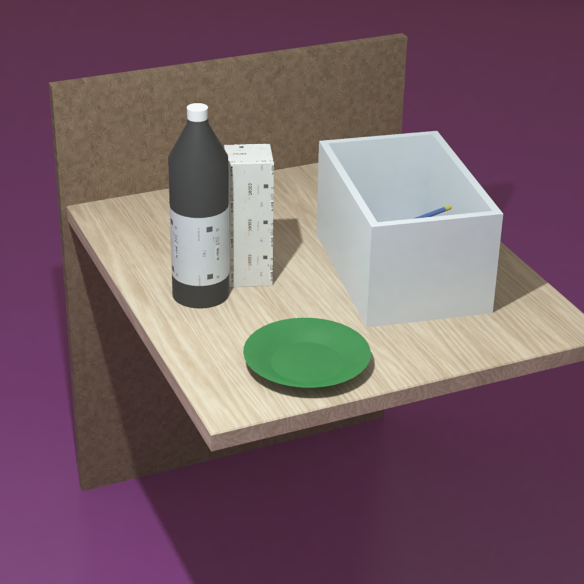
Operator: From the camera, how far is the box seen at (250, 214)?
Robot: about 2.12 meters
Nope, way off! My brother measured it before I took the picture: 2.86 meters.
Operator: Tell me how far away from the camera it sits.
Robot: 2.86 meters
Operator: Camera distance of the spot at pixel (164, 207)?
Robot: about 3.25 meters
